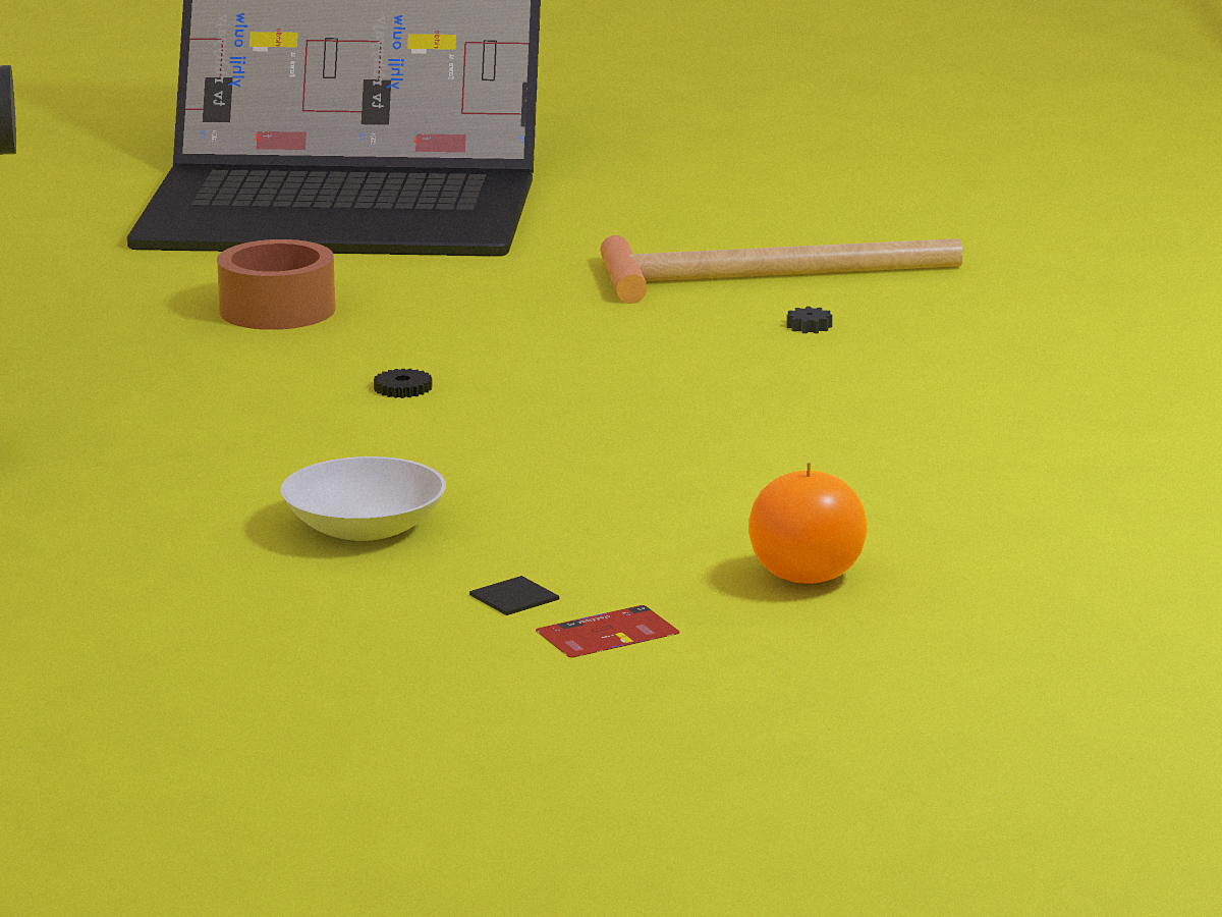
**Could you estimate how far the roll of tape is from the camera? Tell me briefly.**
That's 10.1 feet.

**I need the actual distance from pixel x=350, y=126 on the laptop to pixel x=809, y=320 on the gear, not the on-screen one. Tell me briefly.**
Around 2.1 feet.

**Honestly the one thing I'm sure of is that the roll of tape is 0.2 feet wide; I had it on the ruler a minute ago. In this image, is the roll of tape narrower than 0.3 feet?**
Yes.

